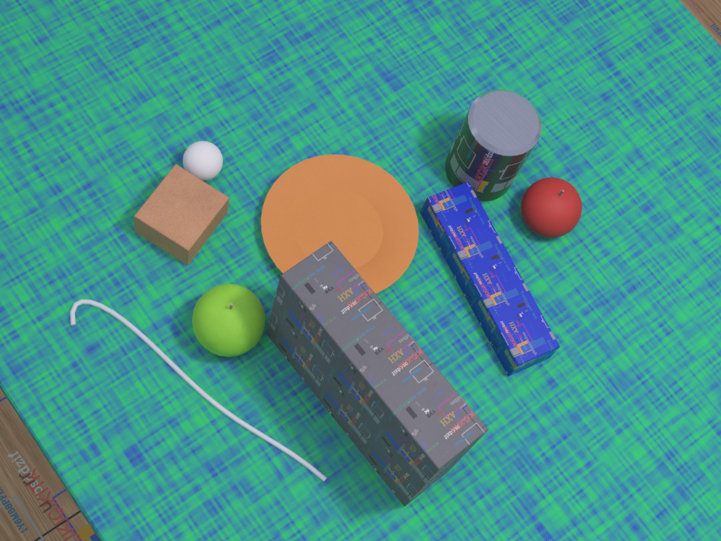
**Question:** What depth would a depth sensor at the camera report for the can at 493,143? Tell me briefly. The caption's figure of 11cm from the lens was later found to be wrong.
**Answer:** About 116.2cm from the camera.

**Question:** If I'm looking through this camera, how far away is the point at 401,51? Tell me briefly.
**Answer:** I'd estimate 131.8cm.

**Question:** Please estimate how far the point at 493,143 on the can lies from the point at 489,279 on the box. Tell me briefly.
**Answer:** Around 13.3cm, point to point.

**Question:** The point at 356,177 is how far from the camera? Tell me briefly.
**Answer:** Maybe 123.7cm.

